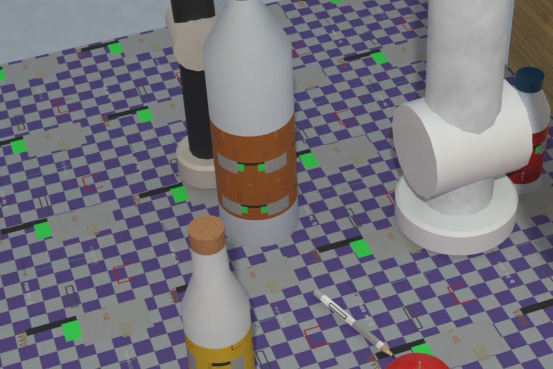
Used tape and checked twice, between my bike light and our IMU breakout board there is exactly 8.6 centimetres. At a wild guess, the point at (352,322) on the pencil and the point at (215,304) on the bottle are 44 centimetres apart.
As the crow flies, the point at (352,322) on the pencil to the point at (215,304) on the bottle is 22.6 centimetres.
